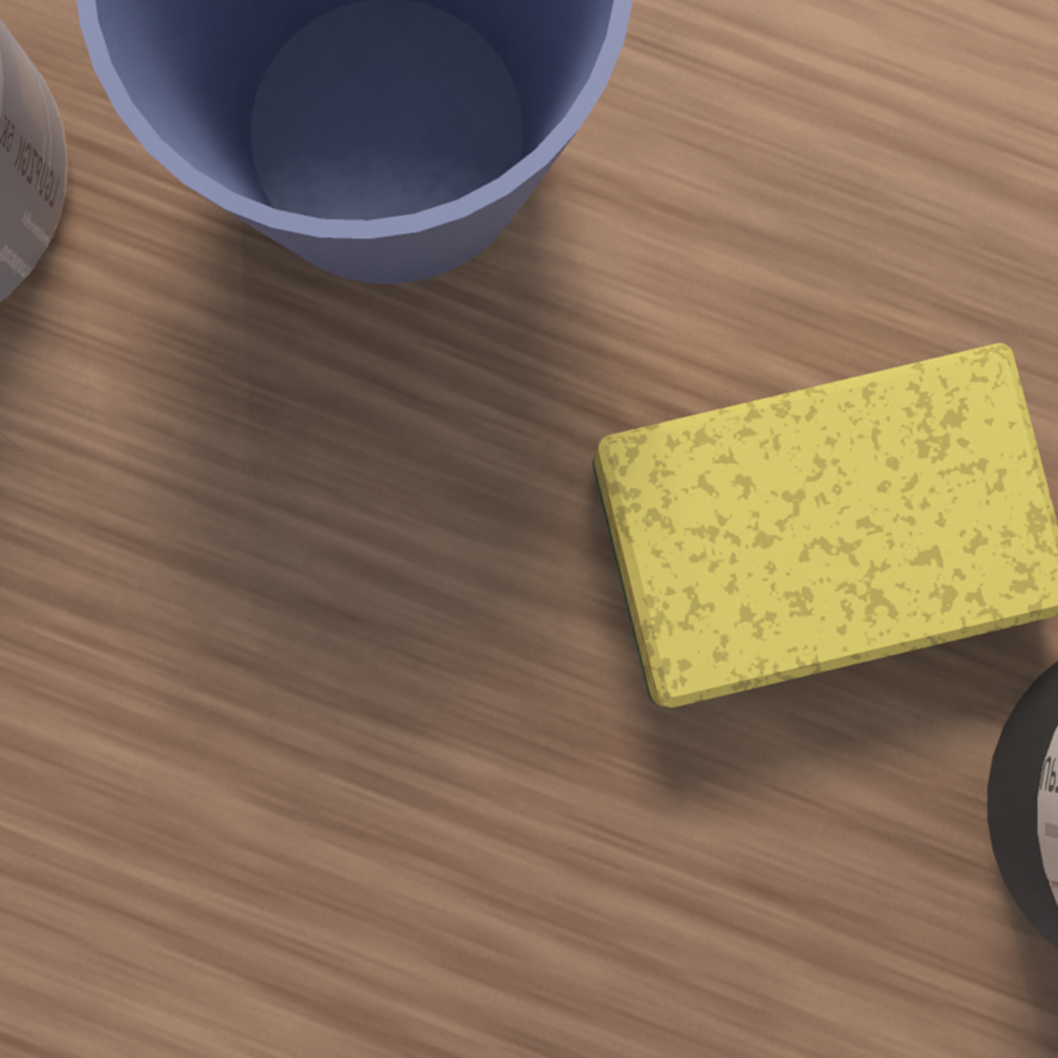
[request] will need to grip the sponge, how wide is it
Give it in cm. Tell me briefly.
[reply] Looks like 5 cm.
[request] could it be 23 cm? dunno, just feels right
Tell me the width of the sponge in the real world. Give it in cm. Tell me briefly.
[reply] Something like 5 cm.
